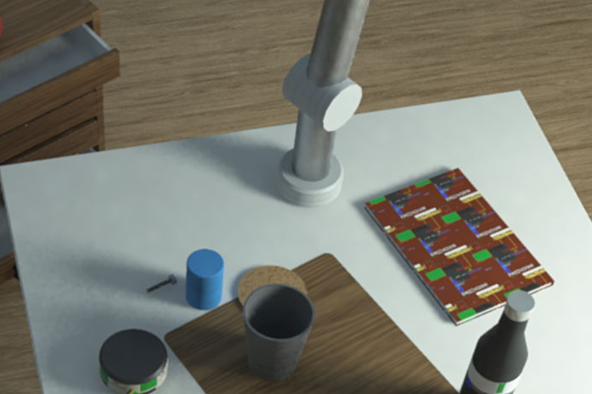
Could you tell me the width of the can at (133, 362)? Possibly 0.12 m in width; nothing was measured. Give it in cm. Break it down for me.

Distance from the camera ~ 157.0 cm
Edge pixels: (99, 362), (166, 362)
Size in the image = 166 - 99 = 67 px
Focal length ~ 1280 px
True size = distance from the camera * size in the image / focal length = 157.0 * 67 / 1280 = 8.2 cm
